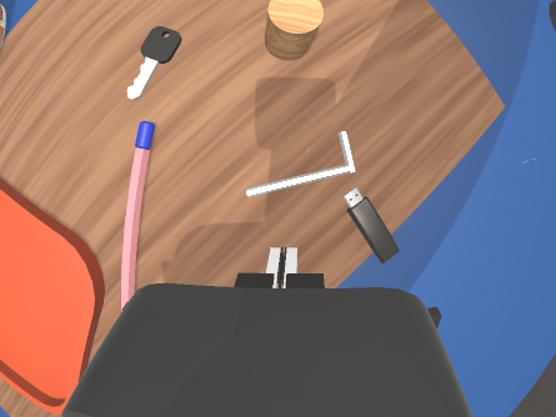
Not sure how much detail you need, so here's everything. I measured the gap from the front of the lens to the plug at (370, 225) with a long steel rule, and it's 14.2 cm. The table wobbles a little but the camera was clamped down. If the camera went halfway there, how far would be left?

7.1 cm

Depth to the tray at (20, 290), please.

13.2 cm

